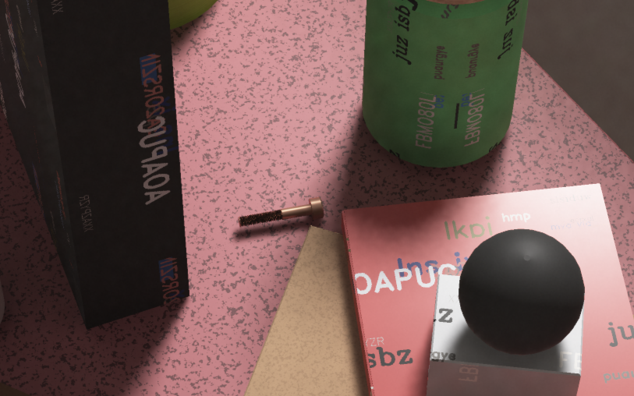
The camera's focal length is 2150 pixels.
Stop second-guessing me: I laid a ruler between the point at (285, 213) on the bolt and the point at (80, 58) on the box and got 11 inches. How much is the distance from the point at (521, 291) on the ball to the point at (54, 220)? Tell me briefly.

It comes to 12.4 inches.

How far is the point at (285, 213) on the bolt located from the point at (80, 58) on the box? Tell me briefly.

It's 11 inches, as stated.

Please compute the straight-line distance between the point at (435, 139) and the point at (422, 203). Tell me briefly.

It comes to 2.7 inches.

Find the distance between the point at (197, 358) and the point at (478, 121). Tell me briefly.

I get 8.9 inches.

